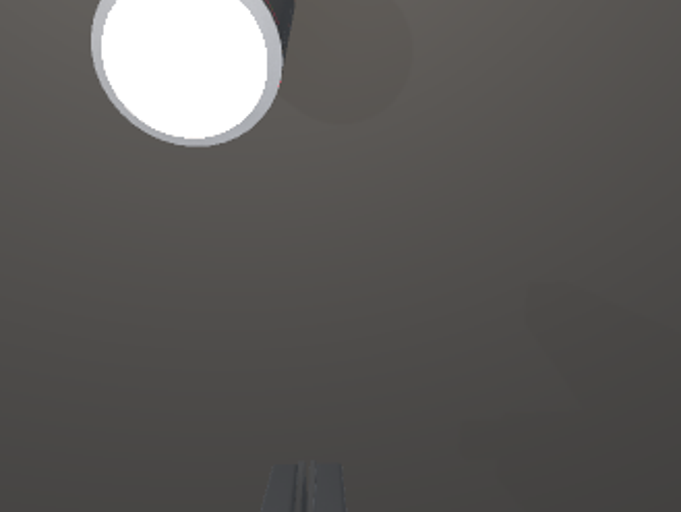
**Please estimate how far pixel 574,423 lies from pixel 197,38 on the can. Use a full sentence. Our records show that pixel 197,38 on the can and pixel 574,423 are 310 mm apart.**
A string stretched from pixel 197,38 on the can to pixel 574,423 would measure 310 mm.

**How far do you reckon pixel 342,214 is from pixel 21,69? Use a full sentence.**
In the real scene, pixel 342,214 and pixel 21,69 are separated by 146 mm, point to point.

